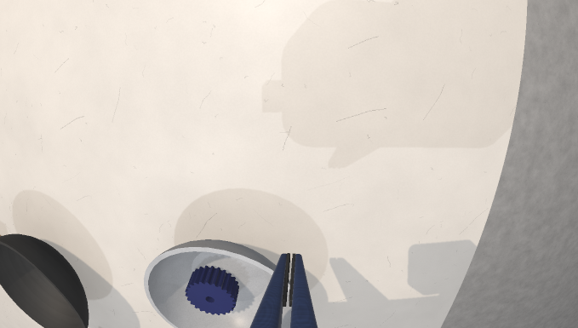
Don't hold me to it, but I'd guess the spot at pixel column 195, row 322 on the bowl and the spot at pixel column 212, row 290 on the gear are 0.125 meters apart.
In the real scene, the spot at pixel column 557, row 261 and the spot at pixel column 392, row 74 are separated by 1.798 meters, point to point.
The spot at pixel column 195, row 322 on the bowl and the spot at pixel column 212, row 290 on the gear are 0.041 meters apart.
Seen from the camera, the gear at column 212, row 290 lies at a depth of 0.171 meters.
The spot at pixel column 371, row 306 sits 0.2 meters from the camera.
